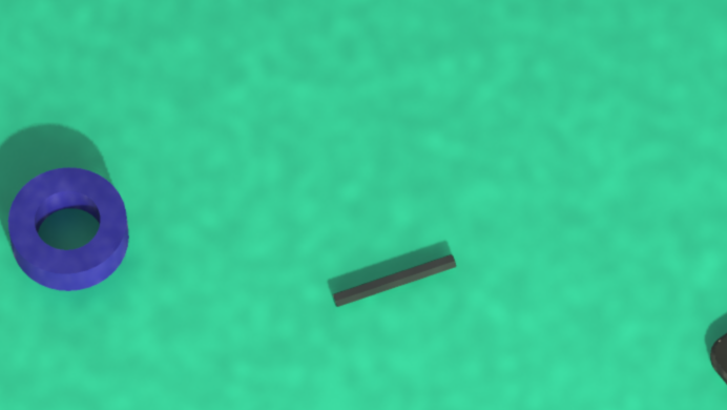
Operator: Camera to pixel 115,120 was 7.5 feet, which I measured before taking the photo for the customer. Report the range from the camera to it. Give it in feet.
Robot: 7.5 feet
